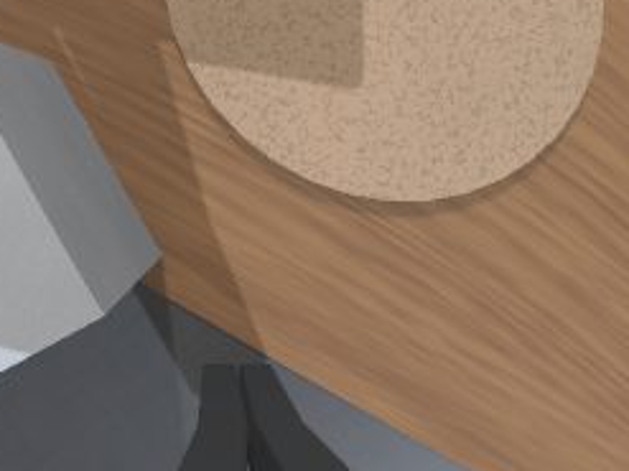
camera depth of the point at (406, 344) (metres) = 0.143
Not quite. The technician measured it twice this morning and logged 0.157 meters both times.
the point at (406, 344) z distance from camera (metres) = 0.157
